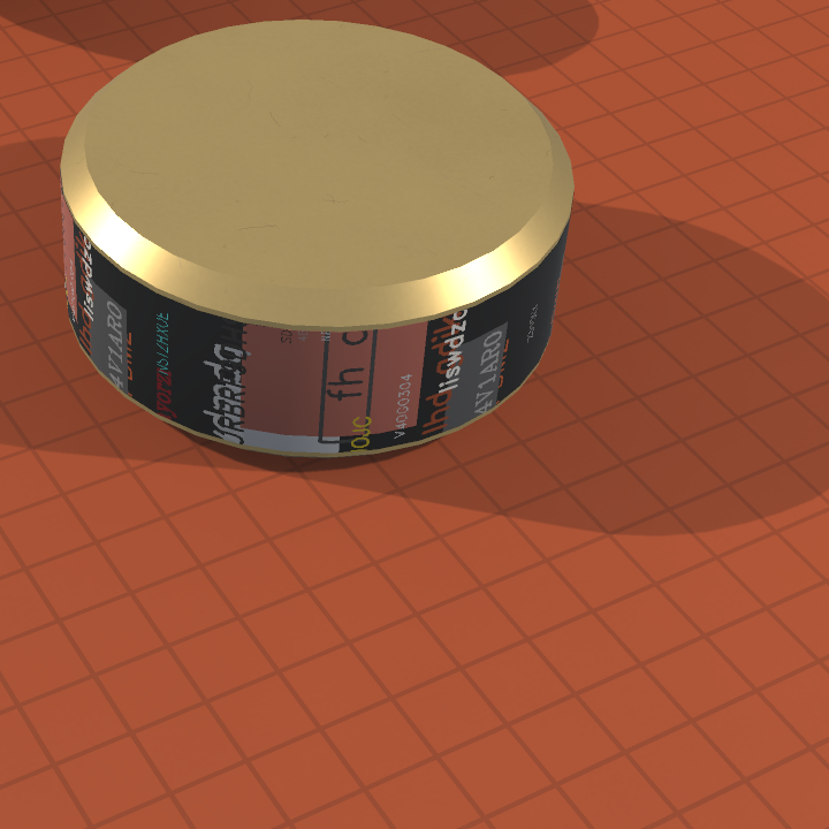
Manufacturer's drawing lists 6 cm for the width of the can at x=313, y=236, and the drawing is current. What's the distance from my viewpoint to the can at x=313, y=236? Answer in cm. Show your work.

Actual size ≈ 6.0 cm (from the question)
Opposite edges: (63, 238), (565, 238)
Size in pixels = 565 - 63 = 502 px
Focal length ≈ 2010 px
Distance = focal length * actual size / size in pixels = 2010 * 6.0 / 502 = 24.0 cm
